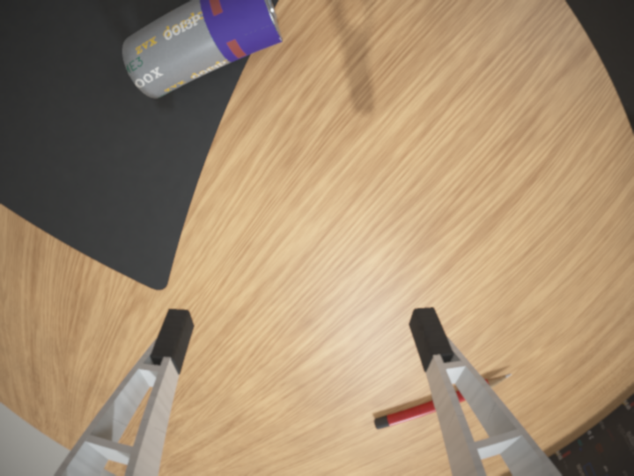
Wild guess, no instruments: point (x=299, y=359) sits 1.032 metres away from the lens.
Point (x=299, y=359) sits 0.22 metres from the camera.
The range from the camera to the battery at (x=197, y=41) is 0.096 metres.
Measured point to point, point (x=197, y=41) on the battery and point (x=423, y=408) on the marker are 0.308 metres apart.
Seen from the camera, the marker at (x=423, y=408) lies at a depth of 0.247 metres.
